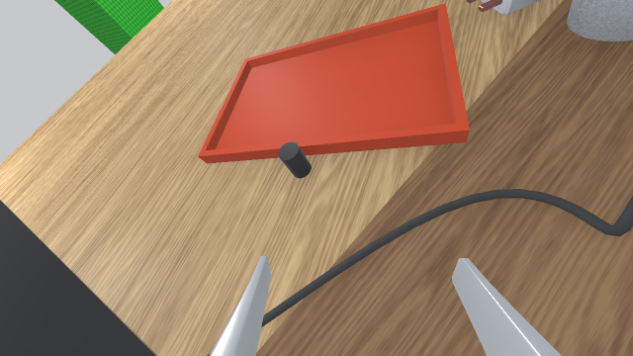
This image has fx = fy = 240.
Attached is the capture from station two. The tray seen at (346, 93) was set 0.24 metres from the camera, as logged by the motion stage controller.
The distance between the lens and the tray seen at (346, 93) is 0.24 metres.
